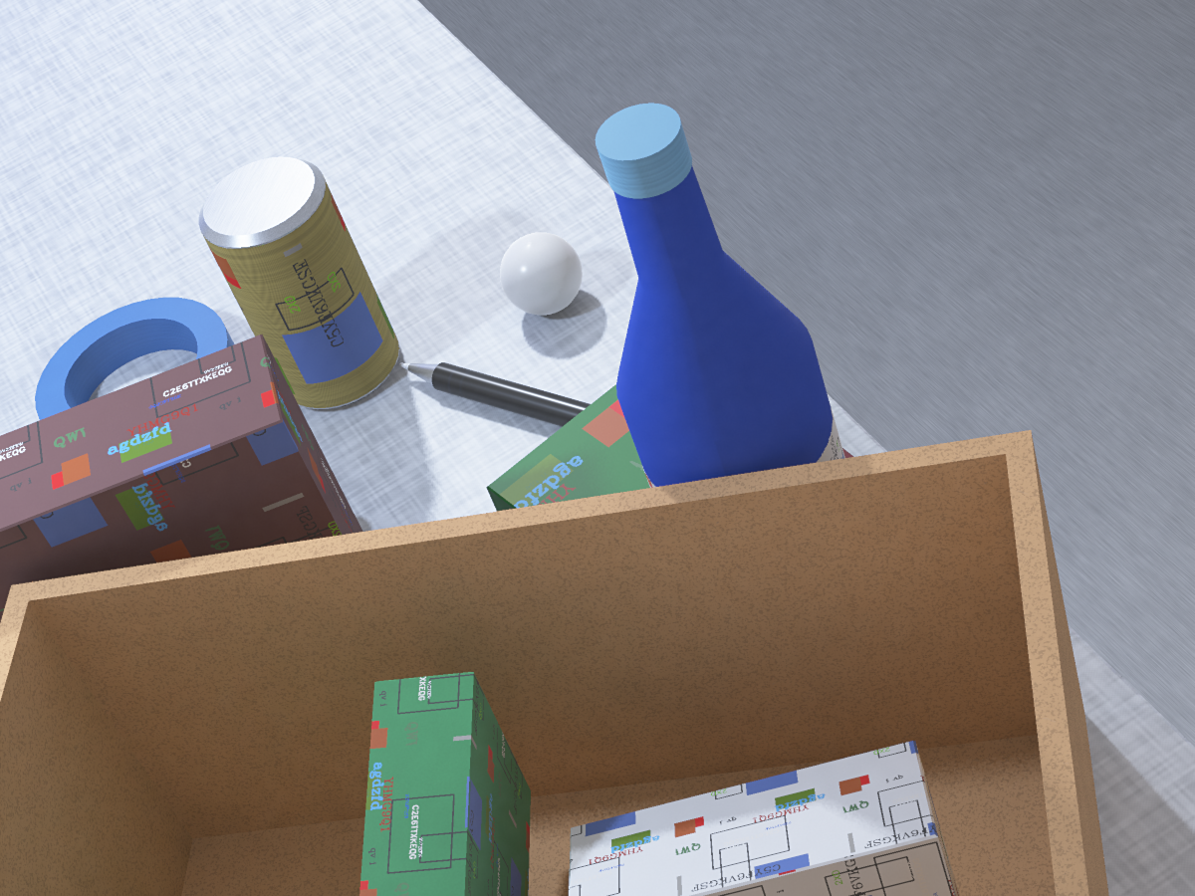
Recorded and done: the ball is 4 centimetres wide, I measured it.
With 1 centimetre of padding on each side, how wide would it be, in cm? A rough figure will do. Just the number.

6

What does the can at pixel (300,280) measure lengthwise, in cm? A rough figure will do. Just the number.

13

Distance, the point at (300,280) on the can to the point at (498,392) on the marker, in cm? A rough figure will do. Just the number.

11

